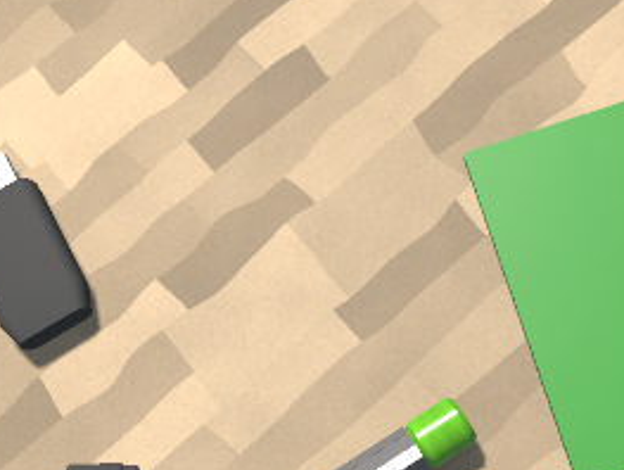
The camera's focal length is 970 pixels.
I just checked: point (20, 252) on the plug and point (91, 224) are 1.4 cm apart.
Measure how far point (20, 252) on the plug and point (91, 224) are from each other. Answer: I get 1.4 cm.
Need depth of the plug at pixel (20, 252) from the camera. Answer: 17.9 cm from the camera.
